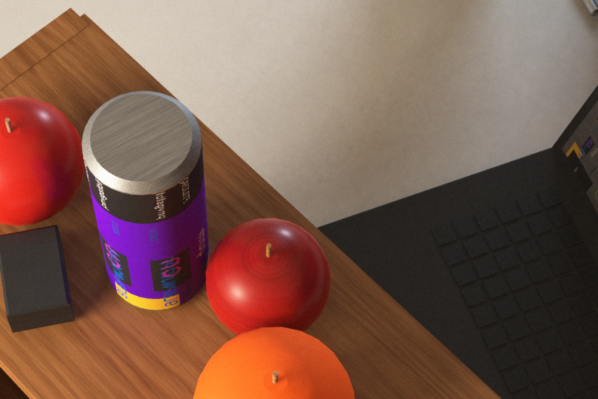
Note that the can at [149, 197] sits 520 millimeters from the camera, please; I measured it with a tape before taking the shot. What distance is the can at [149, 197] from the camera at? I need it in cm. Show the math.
Depth = 52.0 cm (as stated)
Answer: 52.0 cm
